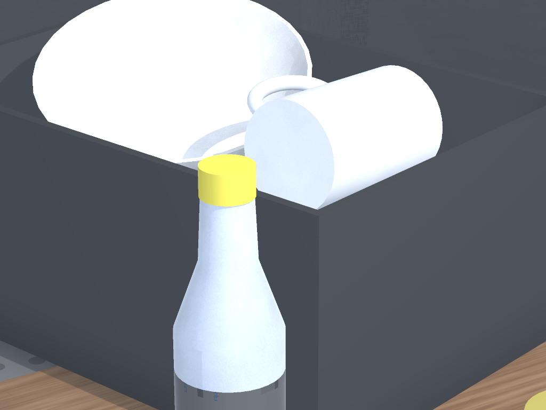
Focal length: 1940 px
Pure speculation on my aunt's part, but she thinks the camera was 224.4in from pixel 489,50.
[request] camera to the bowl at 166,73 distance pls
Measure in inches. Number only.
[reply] 54.2
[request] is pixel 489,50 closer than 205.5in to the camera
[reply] yes
